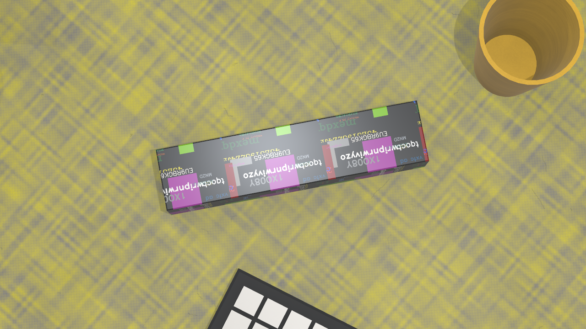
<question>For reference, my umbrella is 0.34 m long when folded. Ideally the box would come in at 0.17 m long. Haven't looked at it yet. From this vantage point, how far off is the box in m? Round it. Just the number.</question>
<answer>1</answer>
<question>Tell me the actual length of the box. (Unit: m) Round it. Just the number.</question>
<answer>0.19</answer>
